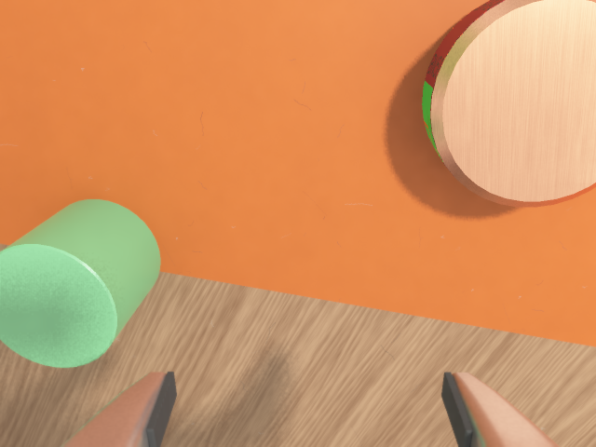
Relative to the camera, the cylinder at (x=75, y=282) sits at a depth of 221 millimeters.
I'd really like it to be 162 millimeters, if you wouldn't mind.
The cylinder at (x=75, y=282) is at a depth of 221 millimeters.
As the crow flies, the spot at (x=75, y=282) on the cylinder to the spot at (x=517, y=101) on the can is 194 millimeters.
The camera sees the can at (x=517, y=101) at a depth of 199 millimeters.
